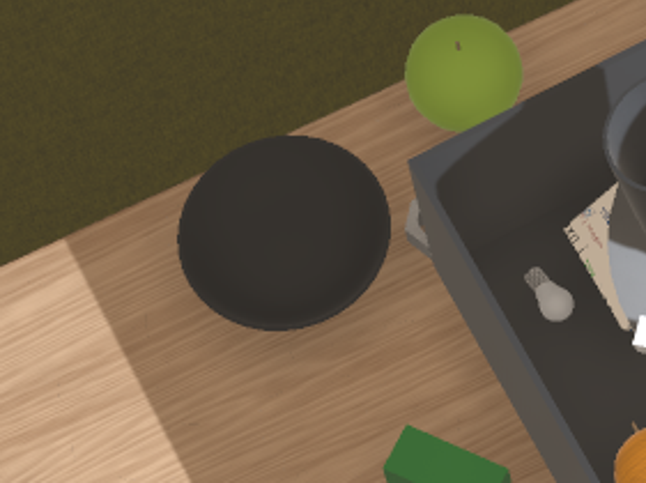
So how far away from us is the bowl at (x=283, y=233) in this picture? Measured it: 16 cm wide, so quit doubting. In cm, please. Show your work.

Real size = 16.0 cm (as stated)
Endpoints: (178, 233), (389, 233)
Apparent size = 389 - 178 = 211 px
Focal length ≈ 4130 px
Depth = focal length × real size / apparent size = 4130 × 16.0 / 211 = 313.2 cm
